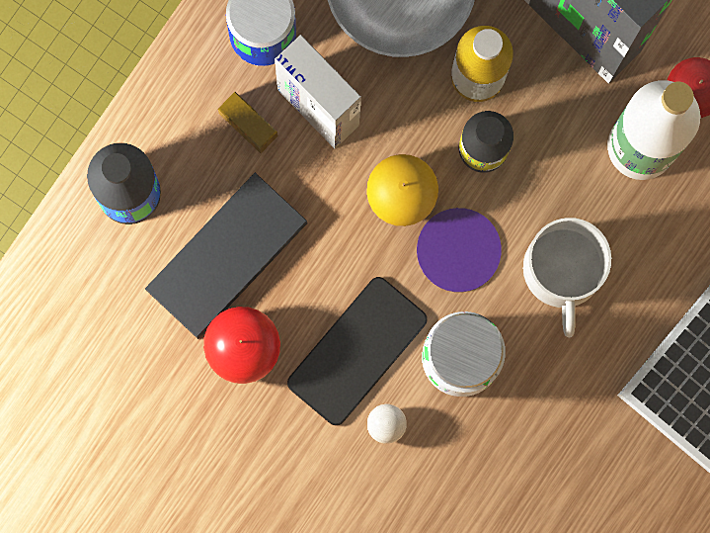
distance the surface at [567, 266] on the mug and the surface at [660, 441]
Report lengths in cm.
22 cm
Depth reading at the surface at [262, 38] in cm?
280 cm
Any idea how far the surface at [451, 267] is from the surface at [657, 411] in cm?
27 cm
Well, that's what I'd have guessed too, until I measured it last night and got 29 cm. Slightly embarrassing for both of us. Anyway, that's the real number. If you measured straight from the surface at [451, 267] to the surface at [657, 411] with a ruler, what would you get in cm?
29 cm
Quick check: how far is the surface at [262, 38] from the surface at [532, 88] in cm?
34 cm
